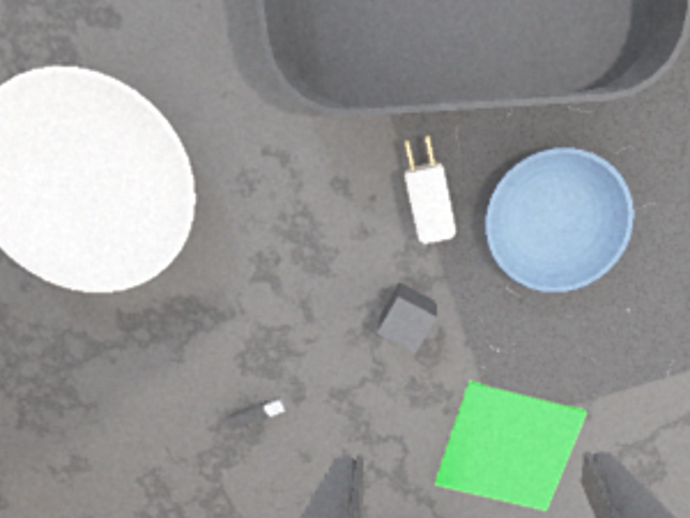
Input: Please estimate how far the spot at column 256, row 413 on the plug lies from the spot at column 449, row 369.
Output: I get 14.2 centimeters.
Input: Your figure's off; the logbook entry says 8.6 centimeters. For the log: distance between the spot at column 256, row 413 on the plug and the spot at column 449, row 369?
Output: It comes to 8.6 centimeters.
